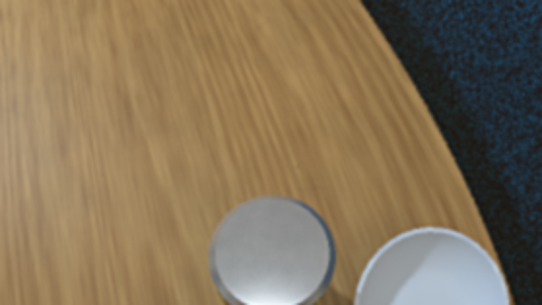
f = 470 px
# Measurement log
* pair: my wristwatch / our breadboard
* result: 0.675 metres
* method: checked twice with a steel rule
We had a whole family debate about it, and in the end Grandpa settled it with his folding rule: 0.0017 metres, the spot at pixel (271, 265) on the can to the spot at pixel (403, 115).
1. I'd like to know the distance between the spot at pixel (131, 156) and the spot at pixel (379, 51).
0.258 metres
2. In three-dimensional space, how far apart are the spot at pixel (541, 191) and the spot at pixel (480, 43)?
0.267 metres
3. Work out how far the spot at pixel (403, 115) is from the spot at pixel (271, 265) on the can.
About 0.238 metres, going by the photo. Is 0.0017 metres a typo?
